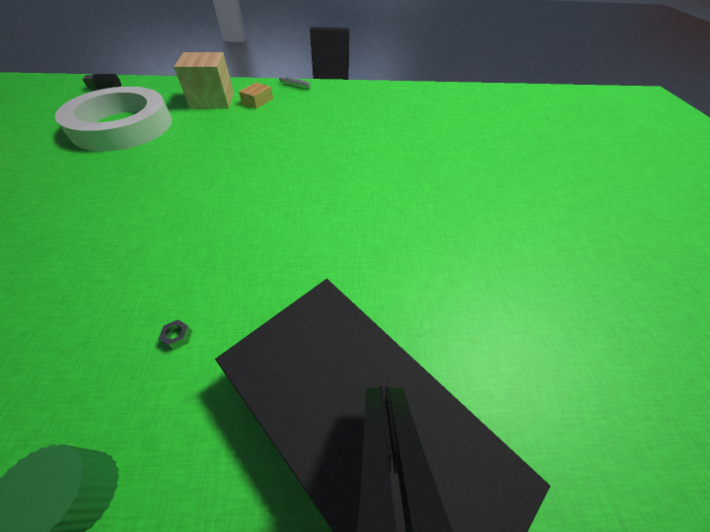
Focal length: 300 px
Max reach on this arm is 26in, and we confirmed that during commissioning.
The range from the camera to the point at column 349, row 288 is 9.3in.
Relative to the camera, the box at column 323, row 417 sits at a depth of 5.8in.
